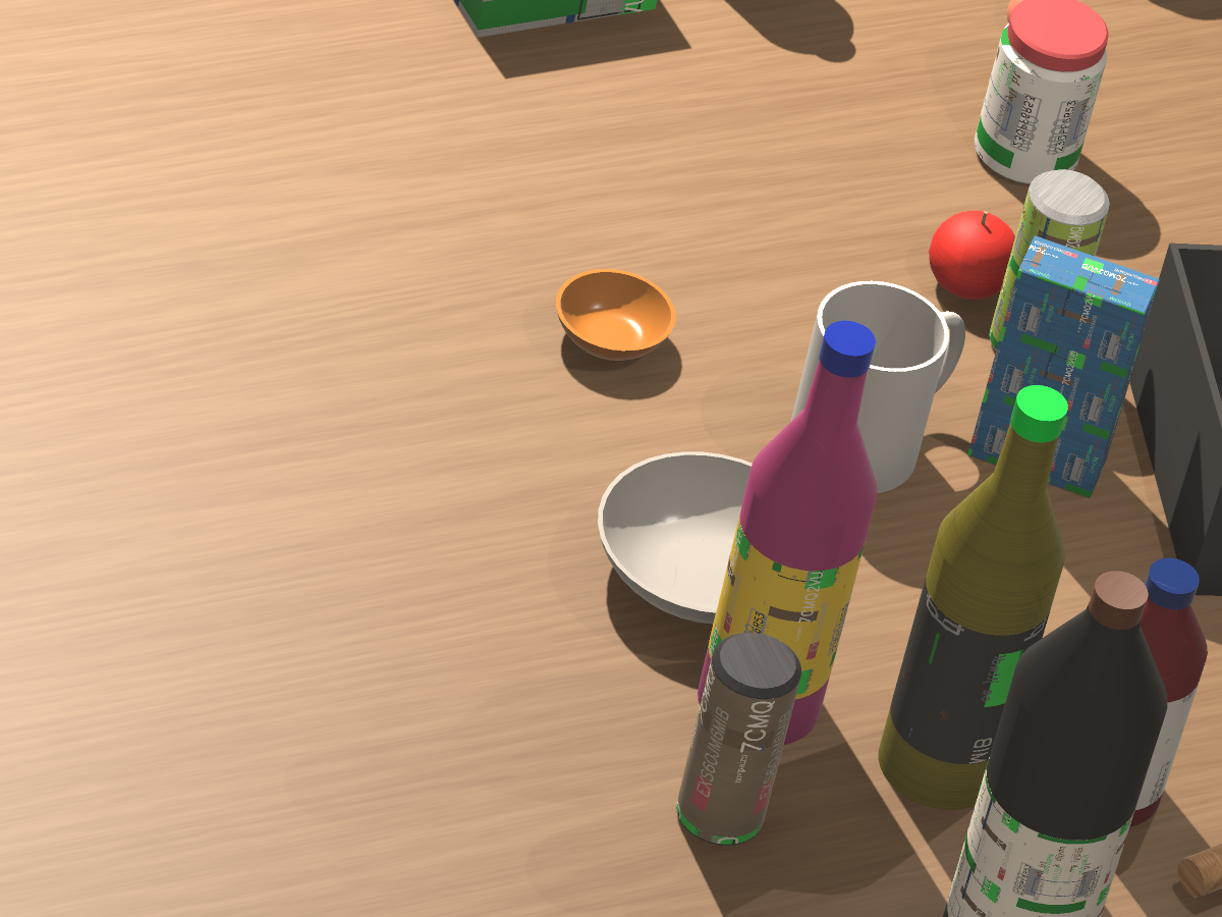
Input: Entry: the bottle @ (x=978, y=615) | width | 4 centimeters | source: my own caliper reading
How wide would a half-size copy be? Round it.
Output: Going by the figure you gave, it's 2 centimeters.
